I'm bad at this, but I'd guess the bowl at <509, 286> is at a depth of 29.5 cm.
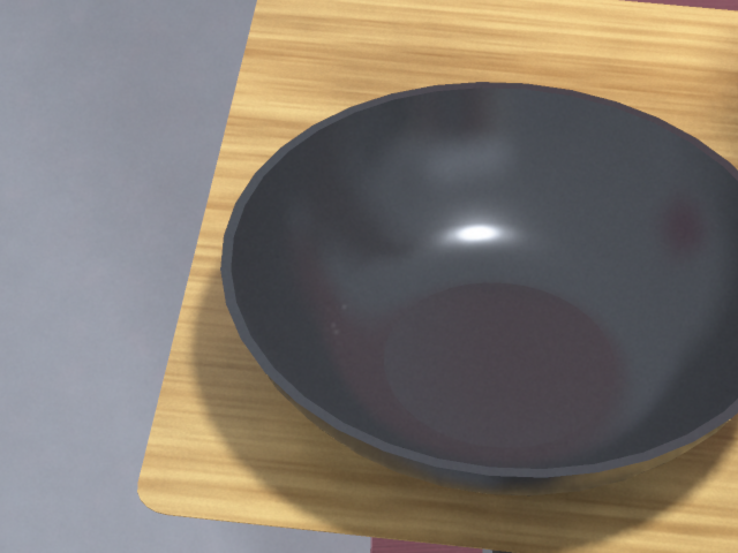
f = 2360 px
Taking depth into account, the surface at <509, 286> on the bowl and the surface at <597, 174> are 4.5 cm apart.
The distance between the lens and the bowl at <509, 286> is 72.7 cm.
